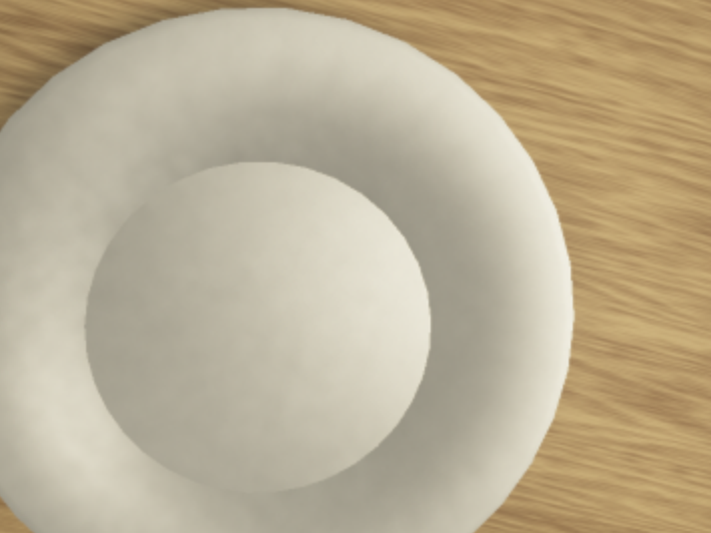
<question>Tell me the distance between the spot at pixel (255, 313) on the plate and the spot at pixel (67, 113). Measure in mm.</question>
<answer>approximately 82 millimetres</answer>
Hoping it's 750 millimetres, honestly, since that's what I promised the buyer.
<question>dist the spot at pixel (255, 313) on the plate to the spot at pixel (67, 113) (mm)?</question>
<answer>approximately 82 millimetres</answer>
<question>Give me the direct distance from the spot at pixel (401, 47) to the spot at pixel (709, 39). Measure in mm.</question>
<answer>approximately 97 millimetres</answer>
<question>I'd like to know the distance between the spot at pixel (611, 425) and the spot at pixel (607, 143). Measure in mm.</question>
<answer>approximately 96 millimetres</answer>
